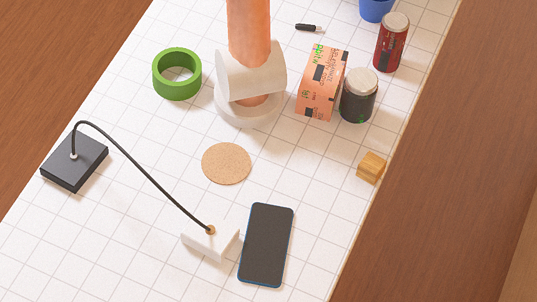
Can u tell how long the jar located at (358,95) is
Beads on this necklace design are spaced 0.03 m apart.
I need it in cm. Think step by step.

Distance from the camera: about 190.1 cm
Edge pixels: (353, 123), (364, 67)
Size in the image = sqrt((364 - 353)^2 + (123 - 67)^2) = 57 px
Focal length: about 1010 px
Actual size = distance from the camera * size in the image / focal length = 190.1 * 57 / 1010 = 10.7 cm
